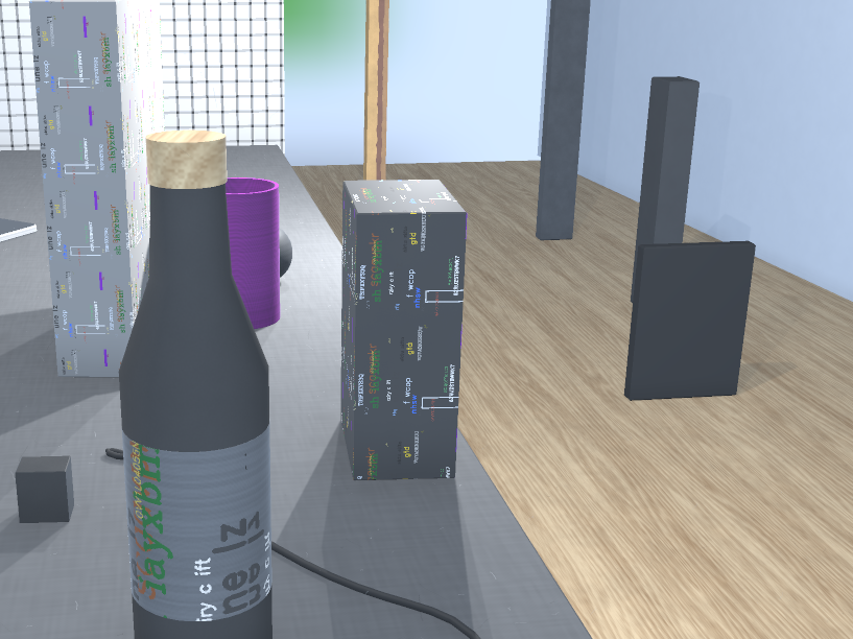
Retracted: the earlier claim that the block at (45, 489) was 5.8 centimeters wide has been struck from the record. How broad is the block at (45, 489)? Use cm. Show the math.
Distance ≈ 62.5 cm
Endpoints: (16, 490), (72, 488)
Apparent size = √((72 - 16)² + (490 - 488)²) = 56 px
Focal length ≈ 1160 px
Actual size = distance · apparent size / focal length = 62.5 · 56 / 1160 = 3.0 cm
